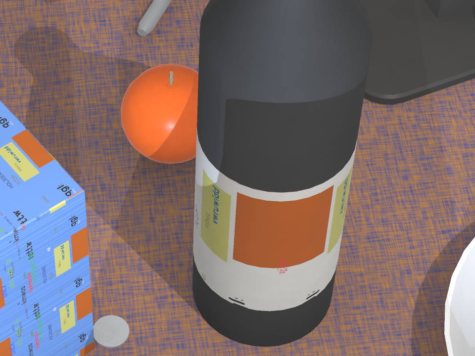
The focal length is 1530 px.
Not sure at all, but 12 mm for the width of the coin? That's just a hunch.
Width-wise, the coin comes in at 22 mm.
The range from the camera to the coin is 934 mm.
